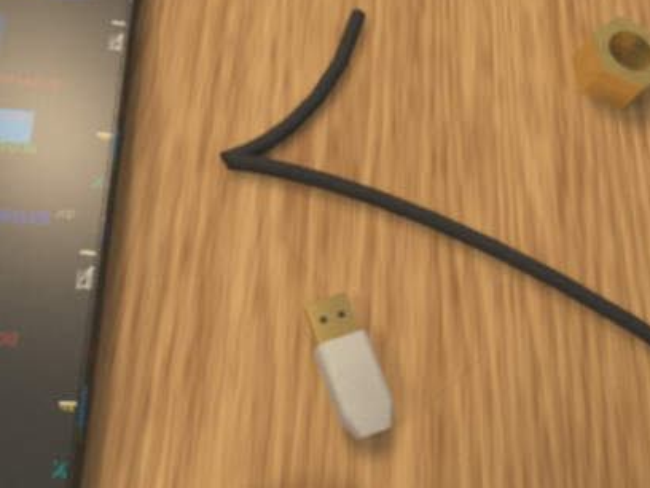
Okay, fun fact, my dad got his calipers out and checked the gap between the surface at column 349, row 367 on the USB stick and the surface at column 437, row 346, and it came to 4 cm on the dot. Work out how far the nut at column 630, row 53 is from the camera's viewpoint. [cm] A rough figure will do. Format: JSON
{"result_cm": 31}
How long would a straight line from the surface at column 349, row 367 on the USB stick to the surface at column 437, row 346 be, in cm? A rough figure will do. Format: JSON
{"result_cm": 4}
